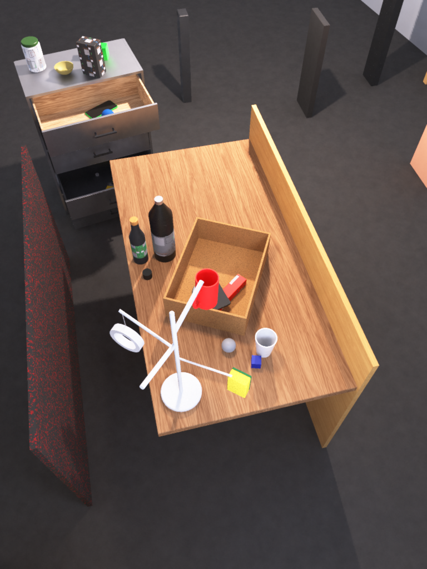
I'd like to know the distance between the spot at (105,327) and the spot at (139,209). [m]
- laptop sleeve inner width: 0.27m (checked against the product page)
About 0.7m
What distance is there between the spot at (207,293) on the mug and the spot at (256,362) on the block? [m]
About 0.4m
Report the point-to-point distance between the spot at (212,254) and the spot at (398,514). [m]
About 1.3m
